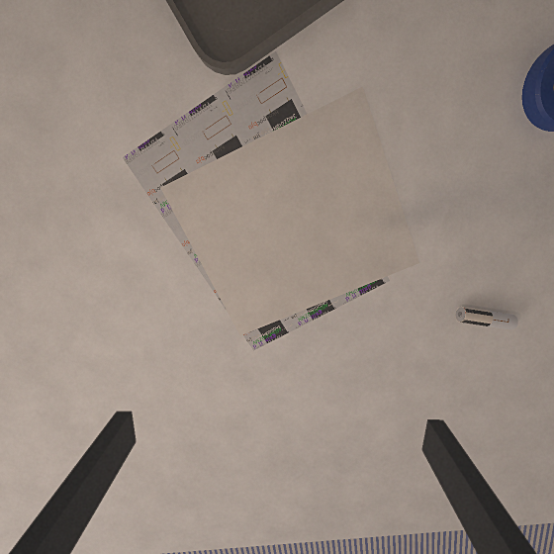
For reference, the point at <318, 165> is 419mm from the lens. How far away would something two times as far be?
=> 838mm.
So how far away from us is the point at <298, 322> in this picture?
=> 491mm.
